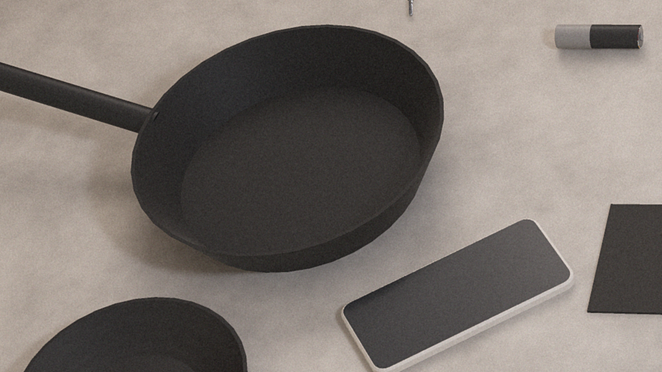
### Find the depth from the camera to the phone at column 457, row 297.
1.8 metres.

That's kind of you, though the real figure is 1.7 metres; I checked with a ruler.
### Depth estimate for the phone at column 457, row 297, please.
1.7 metres.

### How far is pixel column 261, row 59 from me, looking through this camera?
1.88 metres.

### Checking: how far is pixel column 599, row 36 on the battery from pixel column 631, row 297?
0.24 metres.

